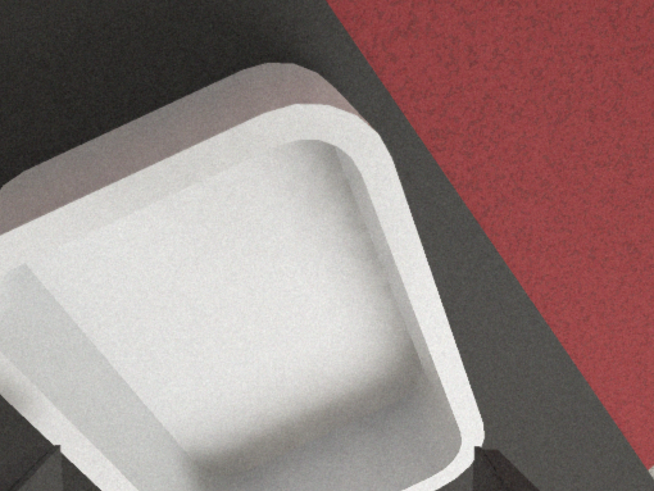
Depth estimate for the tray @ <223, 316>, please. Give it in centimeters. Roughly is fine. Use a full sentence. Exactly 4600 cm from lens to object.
I think there's been a mix-up: it looks like 17 cm, not 4600 cm.

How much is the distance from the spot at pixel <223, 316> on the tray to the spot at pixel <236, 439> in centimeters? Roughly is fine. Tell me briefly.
Approximately 5 cm.

